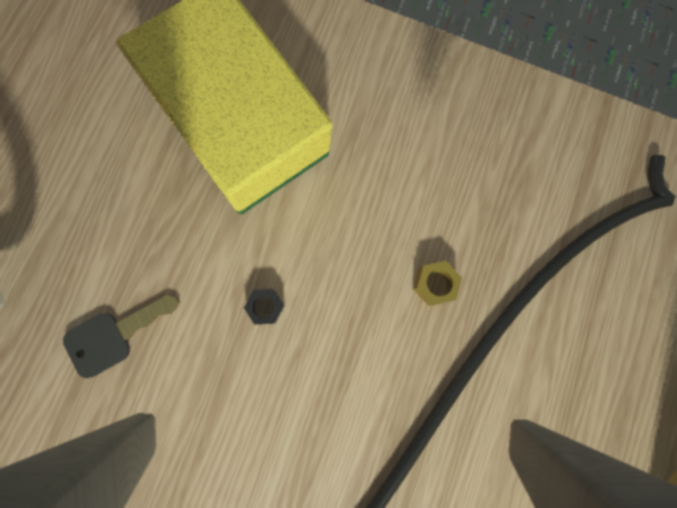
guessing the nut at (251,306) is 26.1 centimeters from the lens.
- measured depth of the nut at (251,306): 20.1 centimeters
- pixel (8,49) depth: 22.1 centimeters
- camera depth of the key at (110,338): 20 centimeters
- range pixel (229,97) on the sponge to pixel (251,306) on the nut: 9.2 centimeters
